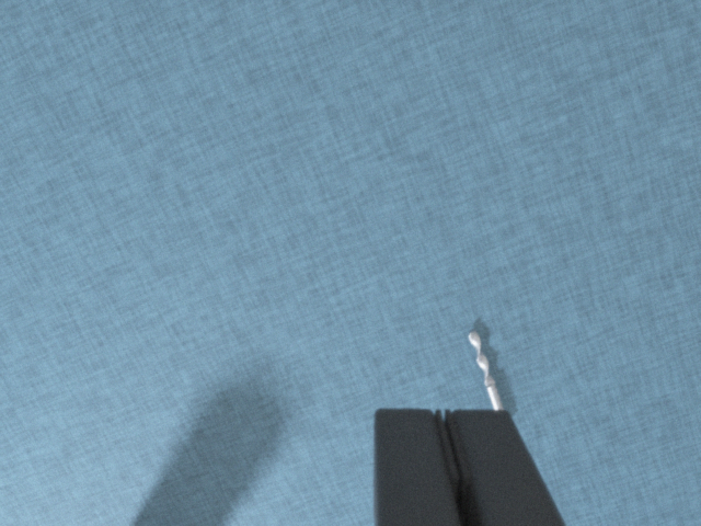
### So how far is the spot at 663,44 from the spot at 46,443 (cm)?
37 cm

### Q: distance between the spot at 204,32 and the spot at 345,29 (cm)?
6.5 cm

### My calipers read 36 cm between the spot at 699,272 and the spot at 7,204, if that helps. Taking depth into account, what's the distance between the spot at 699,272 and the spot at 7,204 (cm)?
36 cm

